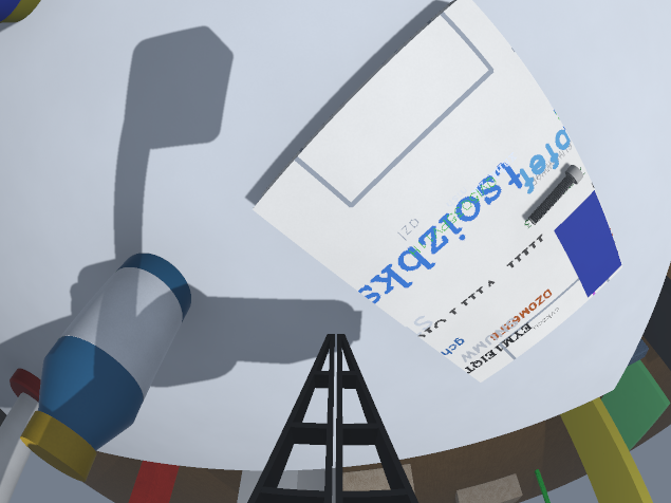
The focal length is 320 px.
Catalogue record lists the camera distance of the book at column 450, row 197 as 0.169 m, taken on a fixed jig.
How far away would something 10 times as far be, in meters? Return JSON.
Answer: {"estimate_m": 1.69}
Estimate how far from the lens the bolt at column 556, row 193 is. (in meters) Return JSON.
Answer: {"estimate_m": 0.158}
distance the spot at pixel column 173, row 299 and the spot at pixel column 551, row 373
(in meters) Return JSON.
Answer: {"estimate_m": 0.387}
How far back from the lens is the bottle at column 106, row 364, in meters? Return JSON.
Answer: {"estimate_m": 0.133}
